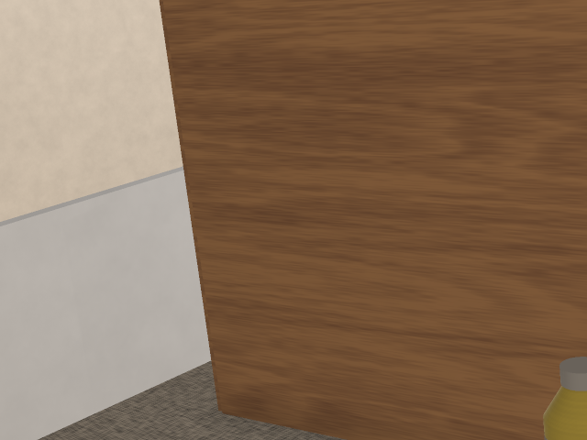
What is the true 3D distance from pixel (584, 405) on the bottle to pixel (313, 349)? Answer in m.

Approximately 0.29 m.

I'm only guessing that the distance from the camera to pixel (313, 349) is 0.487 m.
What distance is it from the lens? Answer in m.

It's 1.042 m away.

